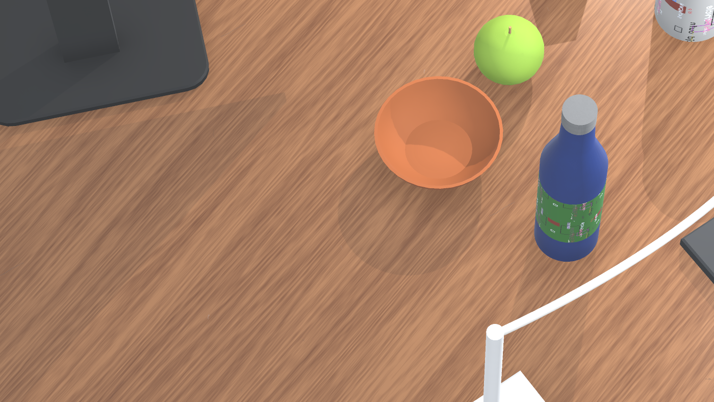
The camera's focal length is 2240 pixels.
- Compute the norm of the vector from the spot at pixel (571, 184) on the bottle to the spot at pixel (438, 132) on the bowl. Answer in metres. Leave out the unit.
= 0.23
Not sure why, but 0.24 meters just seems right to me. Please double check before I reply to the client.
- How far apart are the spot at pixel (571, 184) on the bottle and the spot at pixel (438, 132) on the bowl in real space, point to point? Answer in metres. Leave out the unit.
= 0.23
